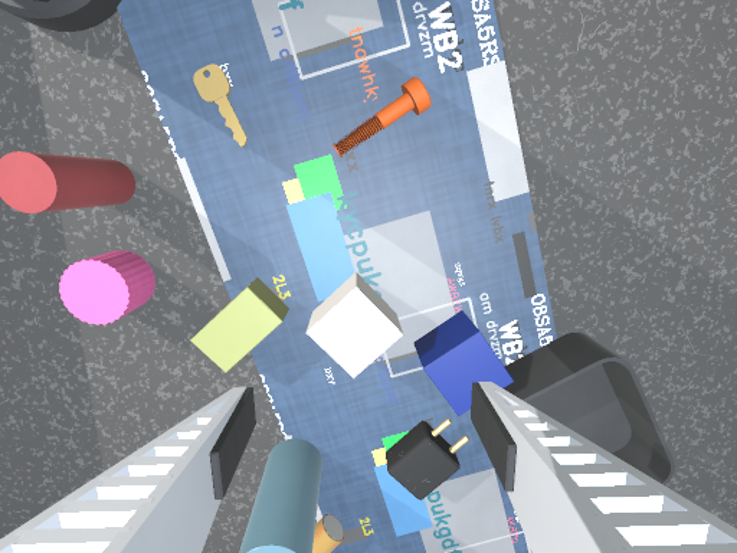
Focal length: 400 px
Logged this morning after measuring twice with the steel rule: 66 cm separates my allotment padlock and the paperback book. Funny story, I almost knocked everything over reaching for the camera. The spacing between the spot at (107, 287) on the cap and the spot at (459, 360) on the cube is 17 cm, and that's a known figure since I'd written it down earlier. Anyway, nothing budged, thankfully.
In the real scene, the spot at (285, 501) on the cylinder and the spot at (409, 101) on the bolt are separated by 19.6 cm, point to point.
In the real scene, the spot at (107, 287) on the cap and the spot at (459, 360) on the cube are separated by 17 cm, point to point.
